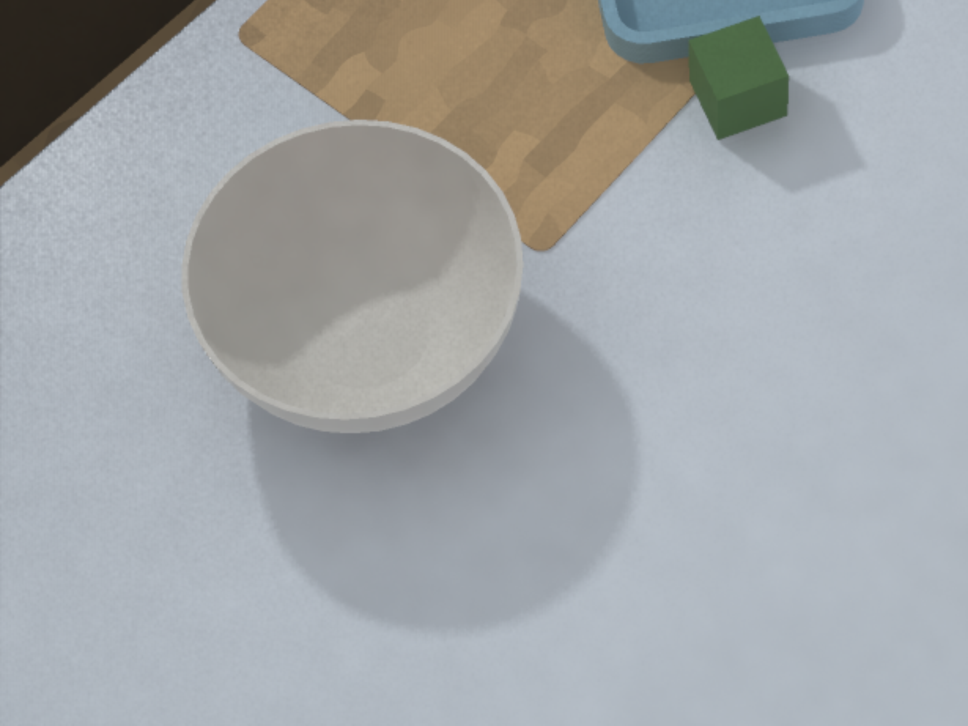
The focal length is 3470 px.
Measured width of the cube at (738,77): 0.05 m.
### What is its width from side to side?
0.05 m

